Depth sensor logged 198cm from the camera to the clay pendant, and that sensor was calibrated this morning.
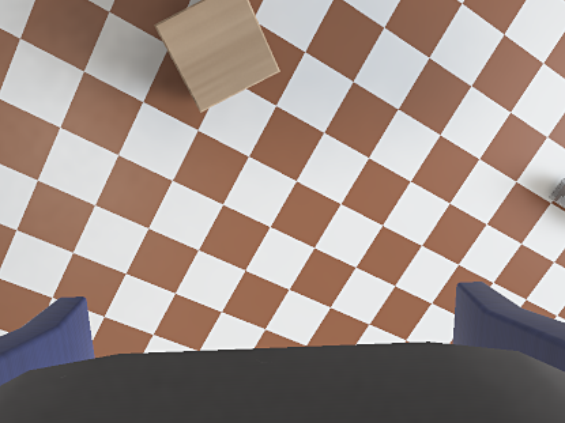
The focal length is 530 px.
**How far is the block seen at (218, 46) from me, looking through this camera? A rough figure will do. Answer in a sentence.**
The depth is 19cm.

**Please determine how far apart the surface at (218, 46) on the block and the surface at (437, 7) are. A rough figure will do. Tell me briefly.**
About 10cm apart.

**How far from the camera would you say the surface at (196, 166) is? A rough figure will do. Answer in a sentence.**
Its depth is about 24cm.

